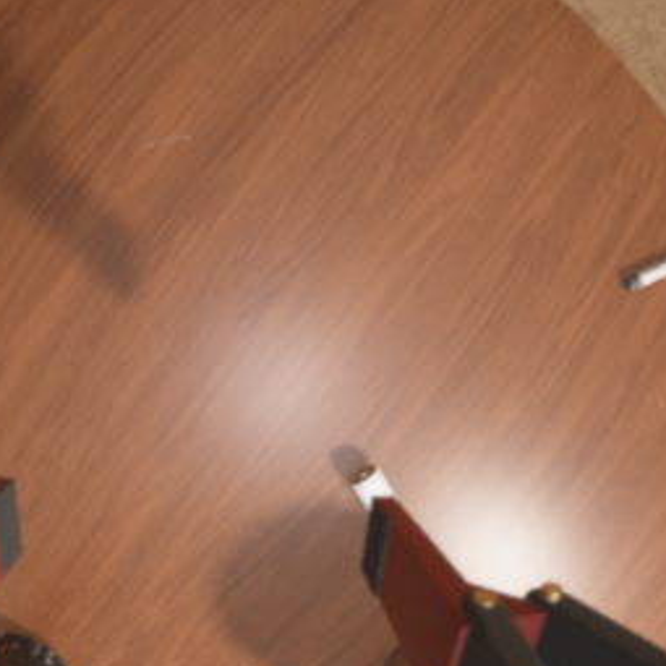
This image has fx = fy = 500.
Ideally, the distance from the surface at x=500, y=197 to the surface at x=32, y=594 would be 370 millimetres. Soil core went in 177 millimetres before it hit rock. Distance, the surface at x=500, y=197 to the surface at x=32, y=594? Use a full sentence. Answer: The segment joining the surface at x=500, y=197 and the surface at x=32, y=594 has a length of 303 millimetres.
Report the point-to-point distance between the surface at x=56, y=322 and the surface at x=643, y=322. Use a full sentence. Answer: The Euclidean distance from the surface at x=56, y=322 to the surface at x=643, y=322 measures 300 millimetres.
